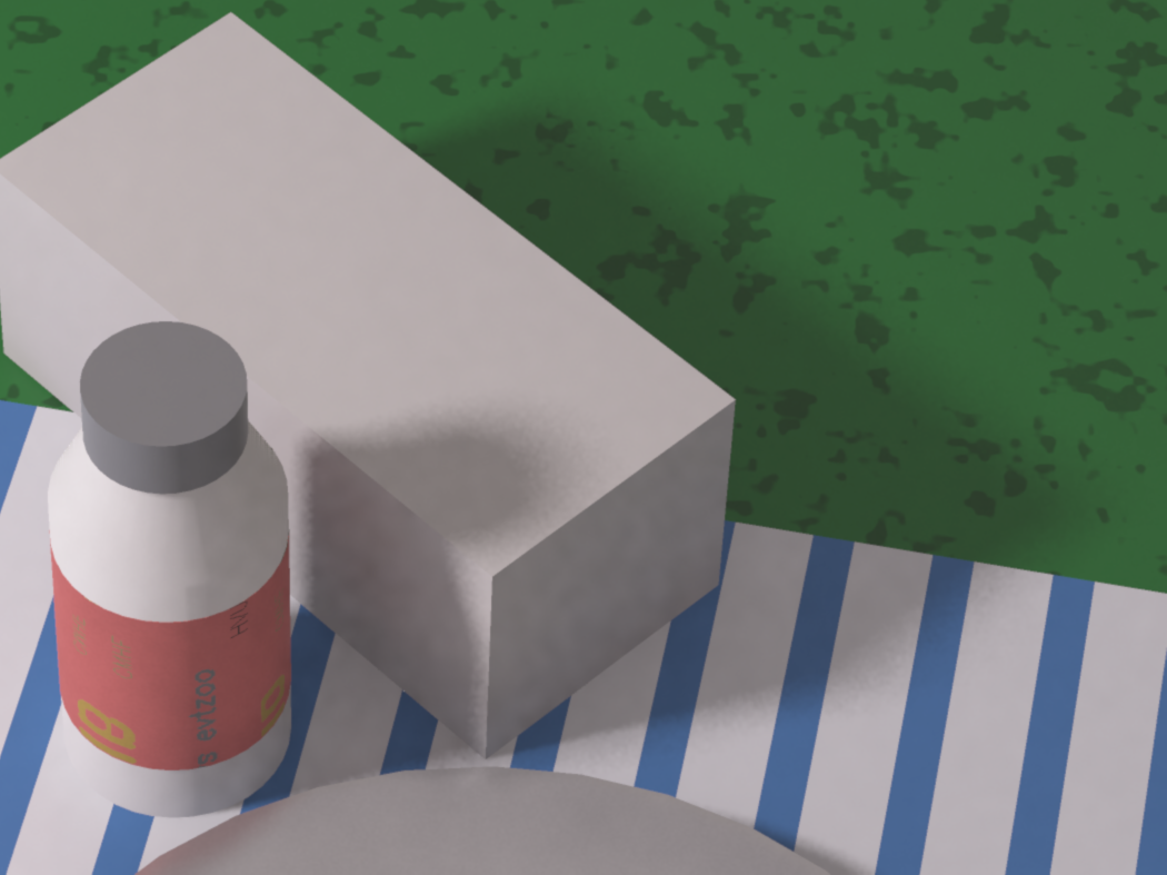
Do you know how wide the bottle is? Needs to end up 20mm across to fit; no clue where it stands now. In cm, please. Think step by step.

Distance from the camera ≈ 91.0 cm
Opposite edges: (53, 572), (289, 566)
Apparent size = sqrt((289 - 53)^2 + (572 - 566)^2) = 236 px
Focal length ≈ 4950 px
Physical size = distance from the camera * apparent size / focal length = 91.0 * 236 / 4950 = 4.3 cm
